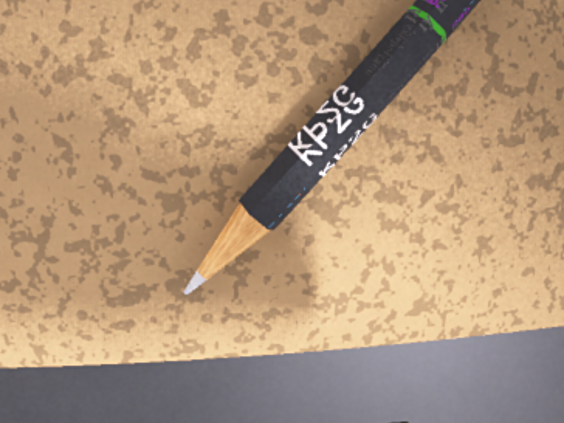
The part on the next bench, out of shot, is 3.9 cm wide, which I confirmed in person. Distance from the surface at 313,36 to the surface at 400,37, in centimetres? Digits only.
1.8
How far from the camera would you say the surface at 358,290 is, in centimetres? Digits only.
13.9
